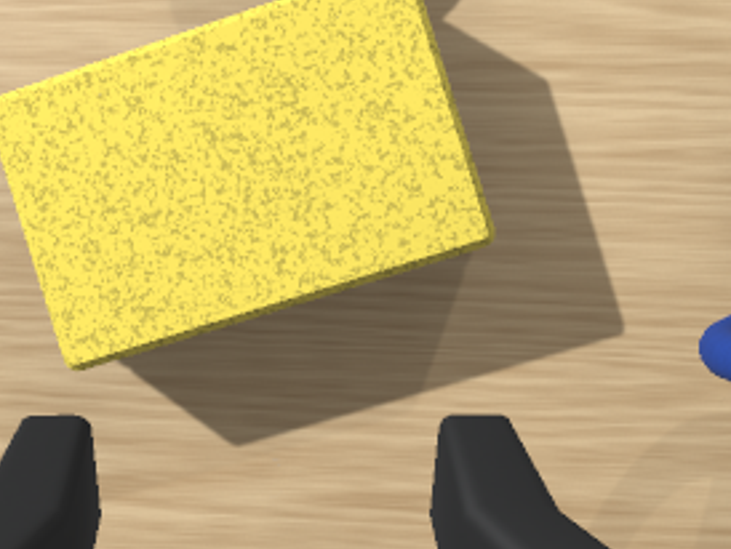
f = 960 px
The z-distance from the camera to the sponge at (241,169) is 23 cm.
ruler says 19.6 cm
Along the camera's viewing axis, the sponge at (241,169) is 19.6 cm out.
